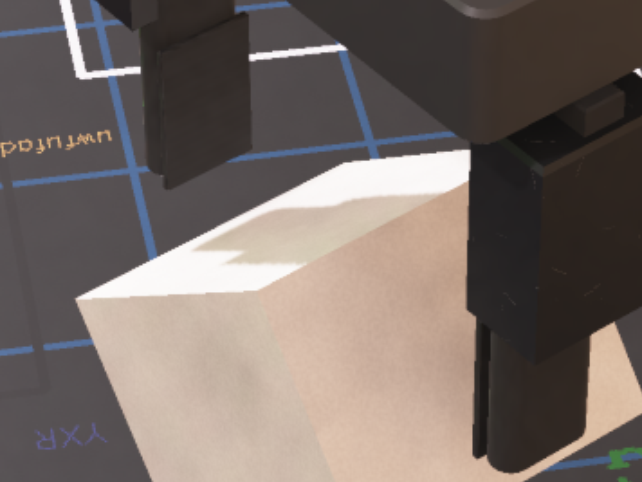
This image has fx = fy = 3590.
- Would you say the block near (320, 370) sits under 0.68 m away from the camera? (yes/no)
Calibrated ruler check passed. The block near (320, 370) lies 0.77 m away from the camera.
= No
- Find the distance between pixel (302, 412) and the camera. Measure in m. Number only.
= 0.77
